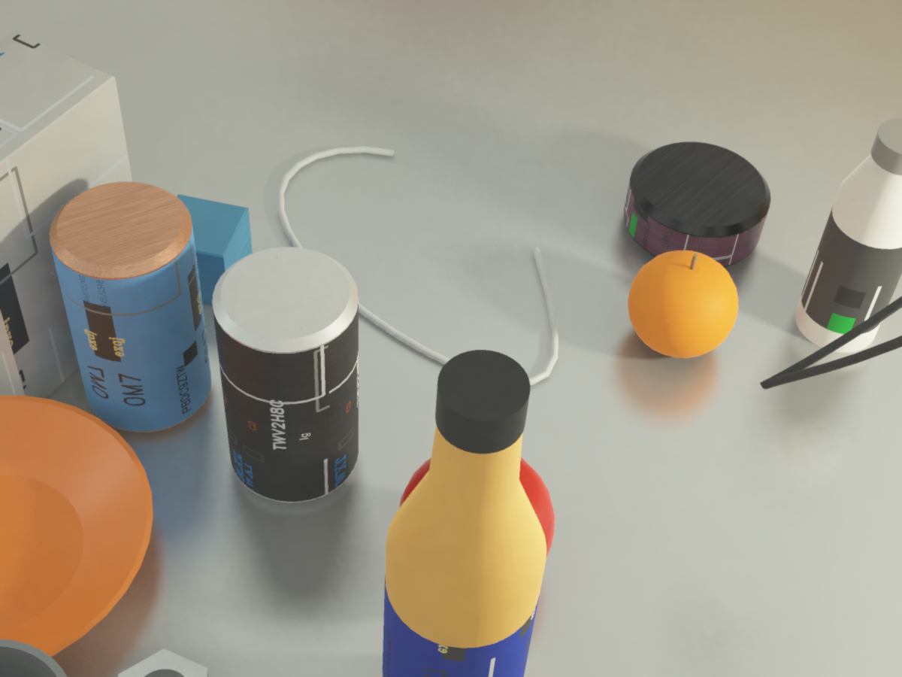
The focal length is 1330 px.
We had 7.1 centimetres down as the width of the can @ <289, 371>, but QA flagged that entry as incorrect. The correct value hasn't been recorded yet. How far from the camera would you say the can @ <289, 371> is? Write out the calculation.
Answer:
Actual size: about 6.4 cm
Edges: (220, 374), (358, 374)
Size in pixels = 358 - 220 = 138 px
Depth = focal length * actual size / size in pixels = 1330 * 6.4 / 138 = 61.7 cm
